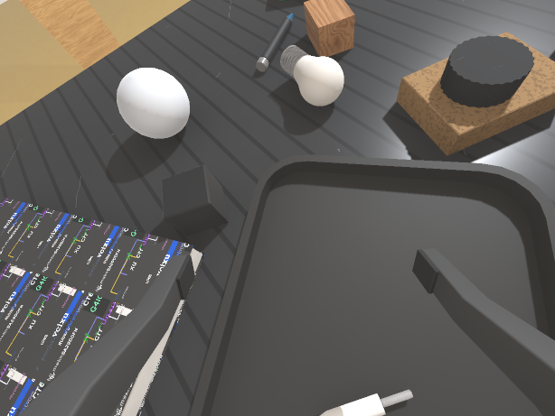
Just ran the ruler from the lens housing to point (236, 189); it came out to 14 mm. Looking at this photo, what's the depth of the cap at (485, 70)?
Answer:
187 mm
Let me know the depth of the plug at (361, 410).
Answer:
146 mm
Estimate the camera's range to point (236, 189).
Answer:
14 mm can't be right. It looks like about 245 mm.
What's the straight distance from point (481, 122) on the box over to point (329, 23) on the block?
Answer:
174 mm
